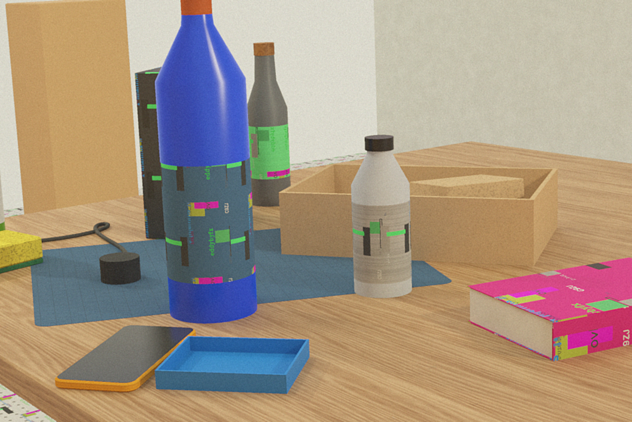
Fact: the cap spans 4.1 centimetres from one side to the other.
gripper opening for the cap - 4.1 centimetres
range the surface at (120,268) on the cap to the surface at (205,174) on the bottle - 22.1 centimetres
